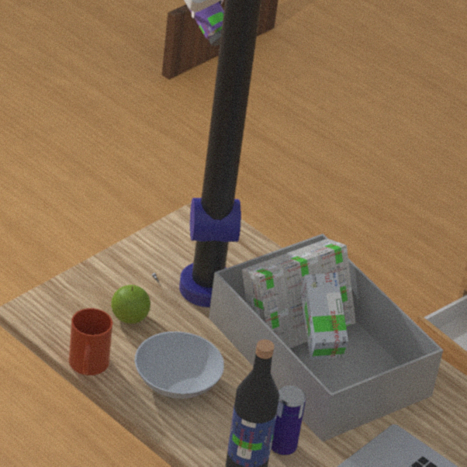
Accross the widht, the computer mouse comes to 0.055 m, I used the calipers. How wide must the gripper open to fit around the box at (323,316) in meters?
0.07 m

